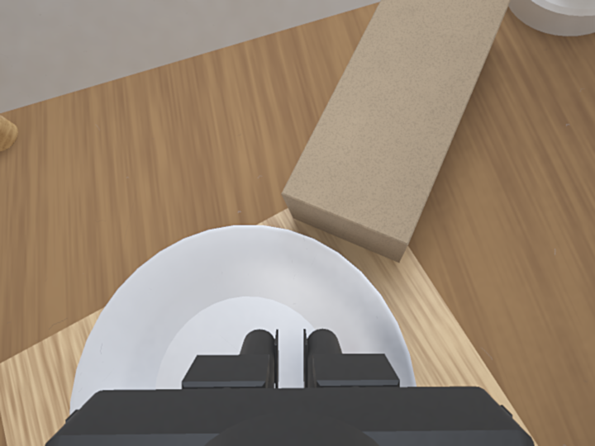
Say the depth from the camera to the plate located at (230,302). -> Its depth is about 26 cm.
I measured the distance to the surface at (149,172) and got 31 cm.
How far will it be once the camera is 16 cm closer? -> That comes to 15 cm.
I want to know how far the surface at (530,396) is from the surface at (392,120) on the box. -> Straight line: 18 cm.
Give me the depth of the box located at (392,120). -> The camera is 24 cm from the box located at (392,120).
